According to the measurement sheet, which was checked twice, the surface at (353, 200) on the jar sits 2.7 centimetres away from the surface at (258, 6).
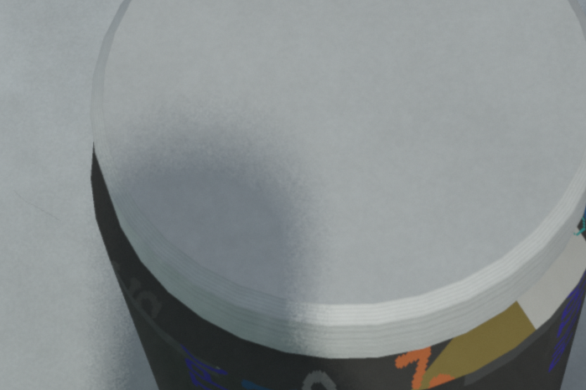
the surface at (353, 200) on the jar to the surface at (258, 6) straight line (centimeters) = 2.7
